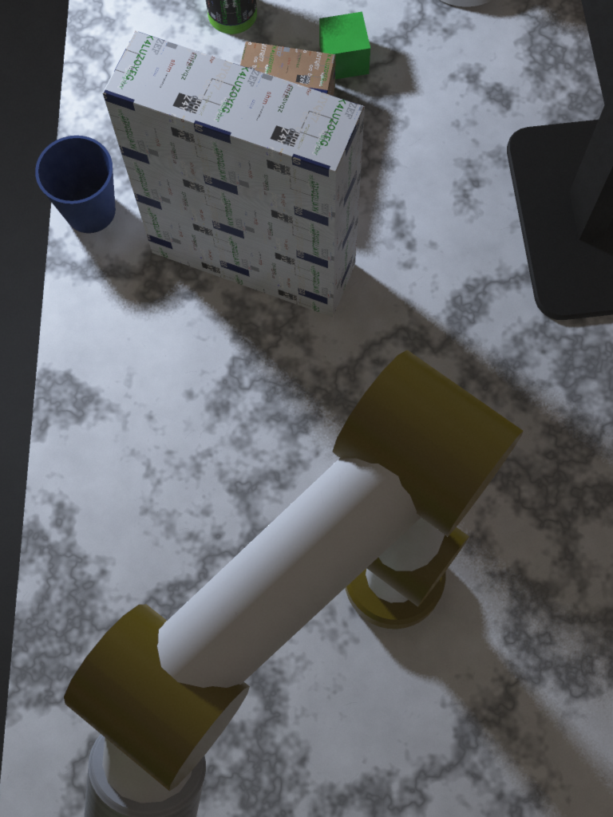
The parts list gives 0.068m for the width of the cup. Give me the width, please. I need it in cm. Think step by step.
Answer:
True size: about 6.8 cm (from the question)
No estimate is needed, so the answer is 6.8 cm.
